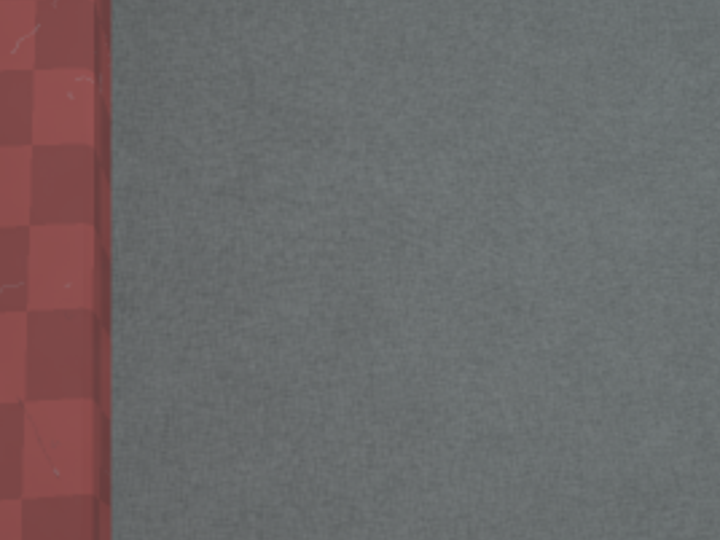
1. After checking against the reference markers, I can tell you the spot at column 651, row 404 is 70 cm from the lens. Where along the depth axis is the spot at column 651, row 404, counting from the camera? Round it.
70 cm.
